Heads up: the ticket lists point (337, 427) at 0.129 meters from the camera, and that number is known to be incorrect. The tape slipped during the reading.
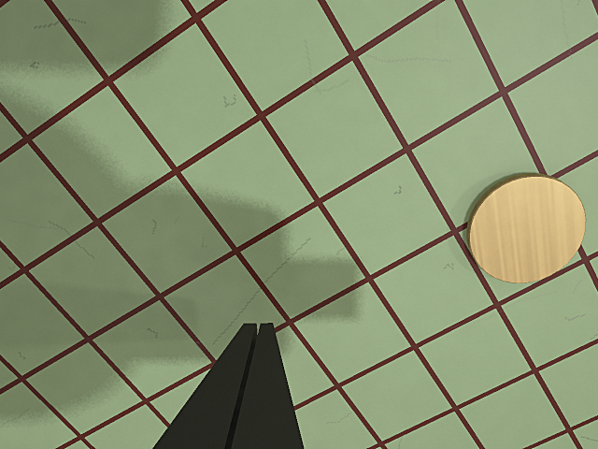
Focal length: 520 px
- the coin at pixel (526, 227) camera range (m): 0.098
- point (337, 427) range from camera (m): 0.12
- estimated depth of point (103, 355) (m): 0.115
